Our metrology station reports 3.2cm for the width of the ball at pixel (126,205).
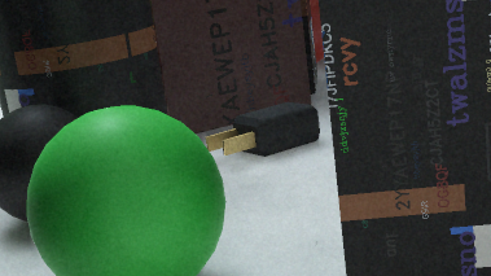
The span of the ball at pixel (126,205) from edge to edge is 3.2cm.
